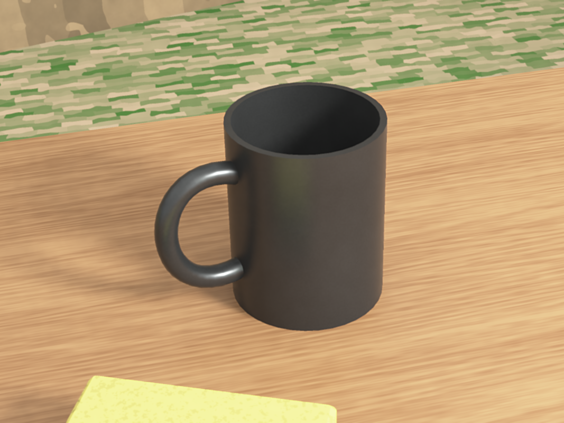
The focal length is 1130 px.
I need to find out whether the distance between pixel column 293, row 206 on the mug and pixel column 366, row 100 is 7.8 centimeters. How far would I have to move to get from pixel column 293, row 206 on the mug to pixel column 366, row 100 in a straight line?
About 6.4 centimeters.
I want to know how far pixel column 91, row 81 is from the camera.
About 253.5 centimeters.
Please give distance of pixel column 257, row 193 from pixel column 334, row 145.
About 6.6 centimeters.
